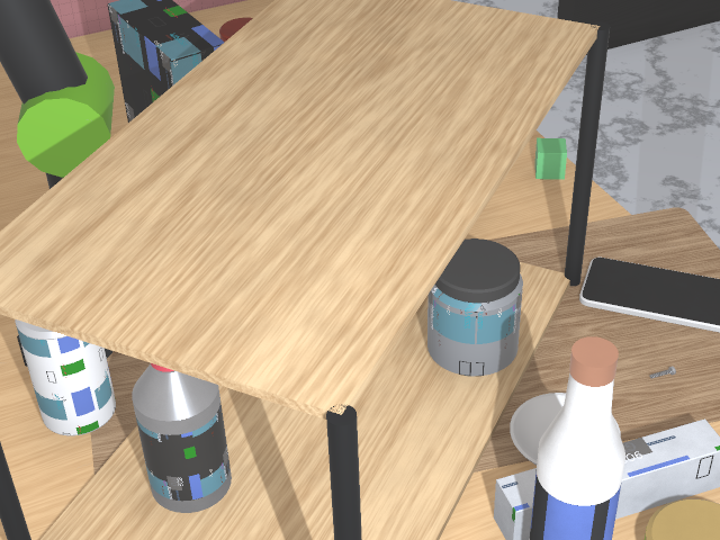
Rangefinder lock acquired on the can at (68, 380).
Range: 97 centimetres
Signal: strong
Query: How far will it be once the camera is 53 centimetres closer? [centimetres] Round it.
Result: That comes to 44 centimetres.
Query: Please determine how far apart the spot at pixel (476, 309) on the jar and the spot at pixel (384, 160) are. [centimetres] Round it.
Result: It comes to 21 centimetres.
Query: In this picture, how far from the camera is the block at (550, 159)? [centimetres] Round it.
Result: The camera is 130 centimetres from the block at (550, 159).
